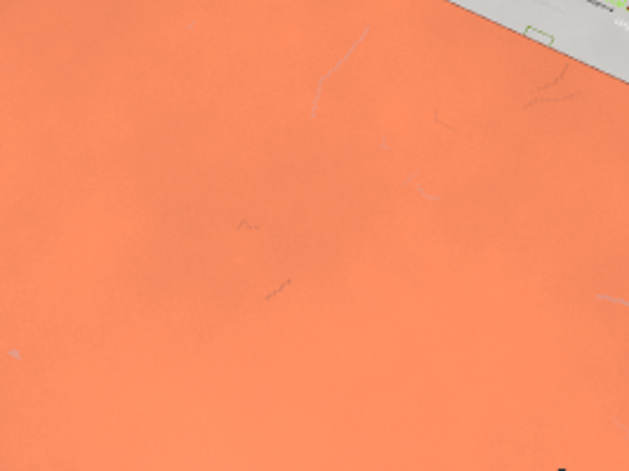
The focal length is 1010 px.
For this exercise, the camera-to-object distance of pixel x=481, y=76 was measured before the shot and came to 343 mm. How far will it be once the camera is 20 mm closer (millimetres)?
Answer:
323
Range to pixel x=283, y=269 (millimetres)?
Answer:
315
